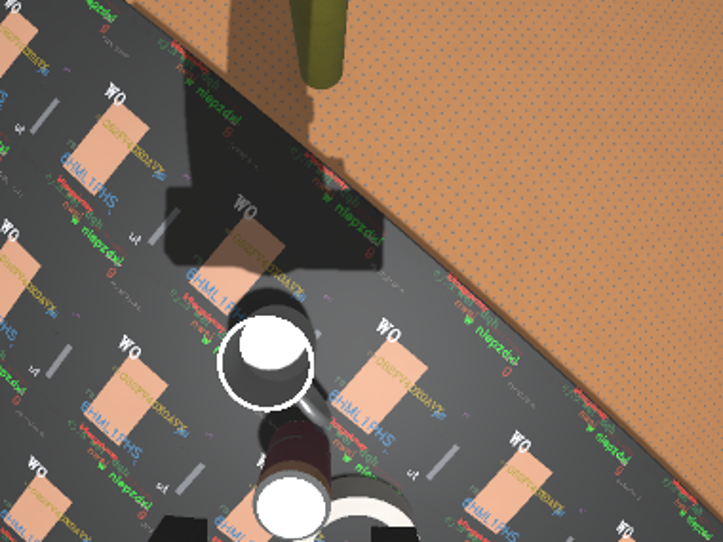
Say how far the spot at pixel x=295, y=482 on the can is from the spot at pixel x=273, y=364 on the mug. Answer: I get 14 centimetres.
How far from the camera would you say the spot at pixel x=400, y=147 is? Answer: Somewhere near 122 centimetres.
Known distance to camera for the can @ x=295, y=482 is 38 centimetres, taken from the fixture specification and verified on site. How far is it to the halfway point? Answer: That comes to 19 centimetres.
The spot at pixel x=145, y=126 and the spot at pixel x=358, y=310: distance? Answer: 25 centimetres
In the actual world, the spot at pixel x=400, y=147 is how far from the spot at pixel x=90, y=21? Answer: Straight line: 80 centimetres.
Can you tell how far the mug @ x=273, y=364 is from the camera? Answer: 51 centimetres.
